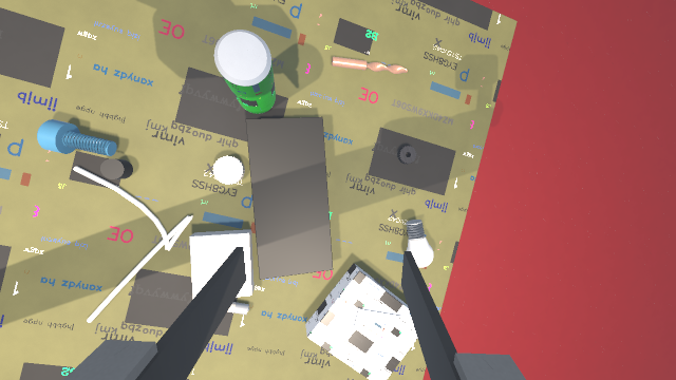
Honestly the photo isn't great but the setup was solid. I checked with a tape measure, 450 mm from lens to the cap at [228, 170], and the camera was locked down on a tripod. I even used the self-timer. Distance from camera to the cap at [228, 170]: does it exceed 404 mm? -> Yes.
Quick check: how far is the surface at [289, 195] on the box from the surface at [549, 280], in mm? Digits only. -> 2149
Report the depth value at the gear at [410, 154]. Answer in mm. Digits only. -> 522
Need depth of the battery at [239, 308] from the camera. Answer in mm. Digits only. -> 471
